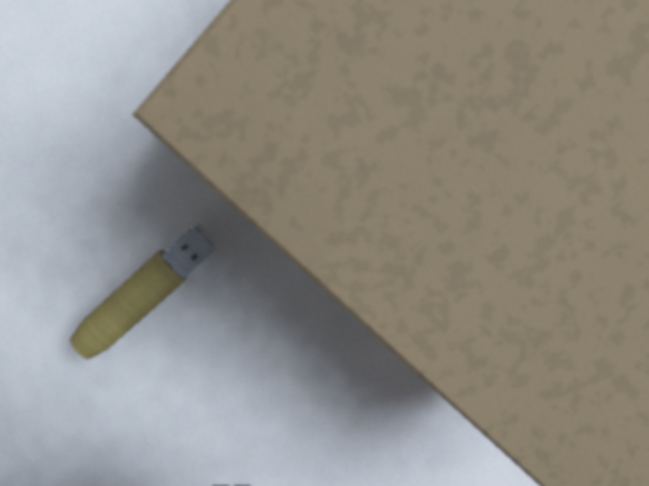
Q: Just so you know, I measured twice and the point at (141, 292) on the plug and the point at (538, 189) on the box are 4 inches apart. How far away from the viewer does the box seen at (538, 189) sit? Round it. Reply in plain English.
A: The depth of the box seen at (538, 189) is 4 inches.
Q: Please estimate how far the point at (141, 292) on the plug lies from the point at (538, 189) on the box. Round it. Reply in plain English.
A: Straight-line distance, the point at (141, 292) on the plug to the point at (538, 189) on the box: 4 inches.
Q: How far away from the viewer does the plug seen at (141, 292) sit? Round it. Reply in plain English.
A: The depth of the plug seen at (141, 292) is 7 inches.
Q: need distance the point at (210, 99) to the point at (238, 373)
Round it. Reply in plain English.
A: From the point at (210, 99) to the point at (238, 373) it is 4 inches.
